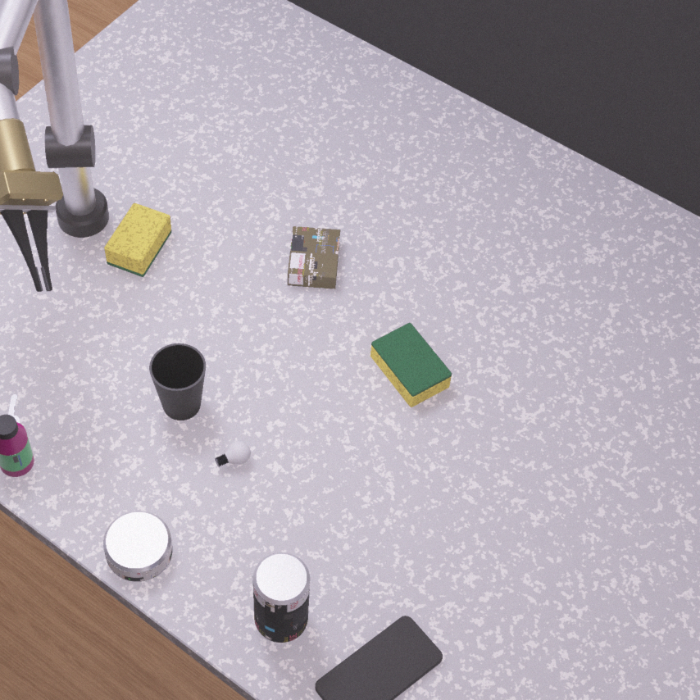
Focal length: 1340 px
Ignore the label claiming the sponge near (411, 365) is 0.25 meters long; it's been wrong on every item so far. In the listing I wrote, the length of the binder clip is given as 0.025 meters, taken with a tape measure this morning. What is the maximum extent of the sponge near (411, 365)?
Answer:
0.11 meters, roughly.
